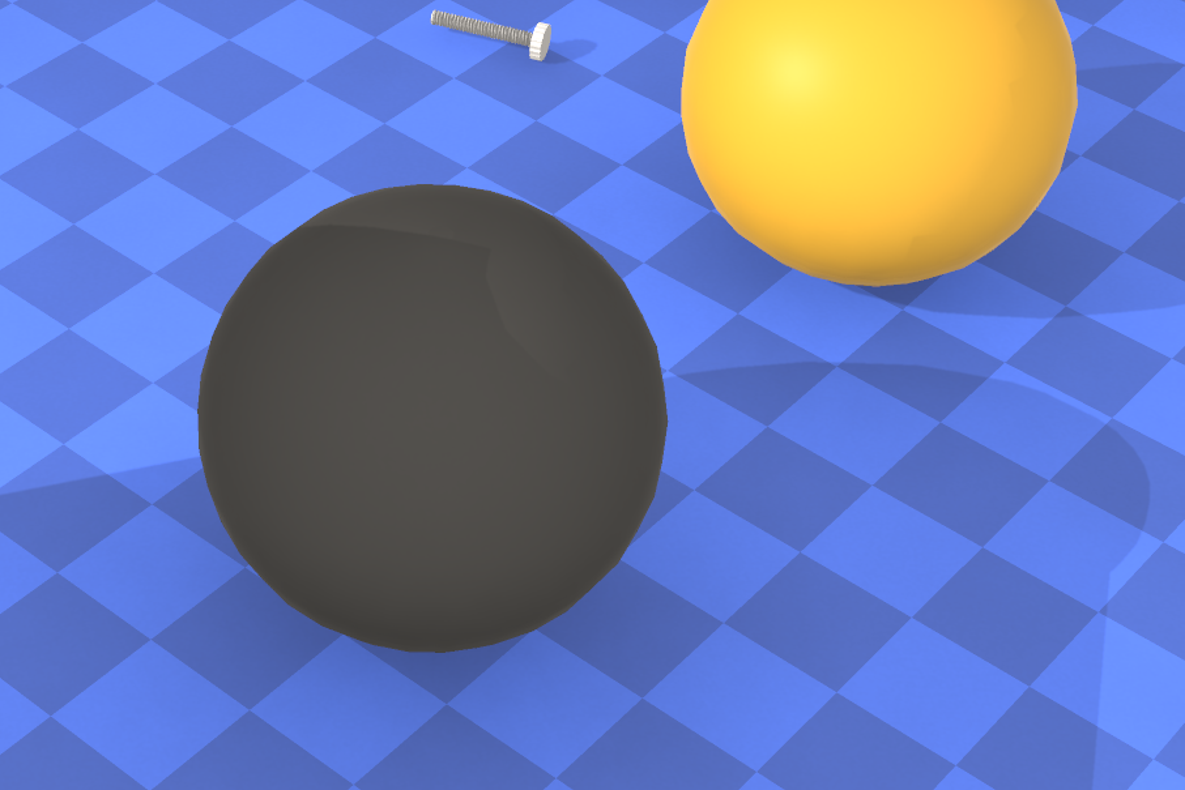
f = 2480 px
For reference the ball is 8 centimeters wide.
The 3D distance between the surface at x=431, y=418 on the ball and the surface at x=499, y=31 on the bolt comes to 22 centimeters.
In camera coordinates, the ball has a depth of 40 centimeters.
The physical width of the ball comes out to 8 centimeters.
